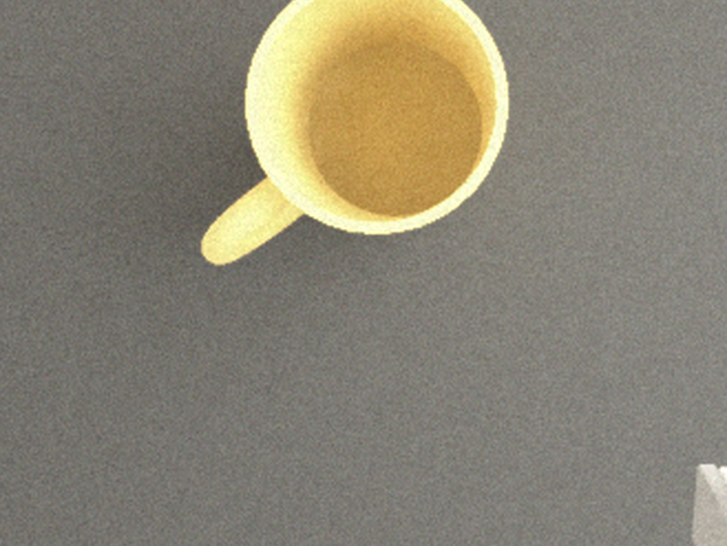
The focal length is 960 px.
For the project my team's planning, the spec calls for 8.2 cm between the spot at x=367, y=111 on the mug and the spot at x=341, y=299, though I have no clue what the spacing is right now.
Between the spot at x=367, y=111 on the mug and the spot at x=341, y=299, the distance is 7.1 cm.
